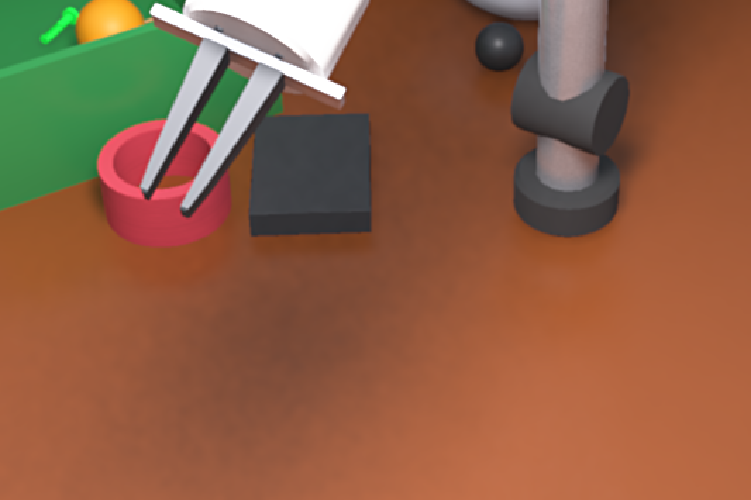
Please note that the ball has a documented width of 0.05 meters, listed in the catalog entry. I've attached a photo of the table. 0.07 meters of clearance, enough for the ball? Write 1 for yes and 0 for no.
1
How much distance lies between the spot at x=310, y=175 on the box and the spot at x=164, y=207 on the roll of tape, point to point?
0.15 meters
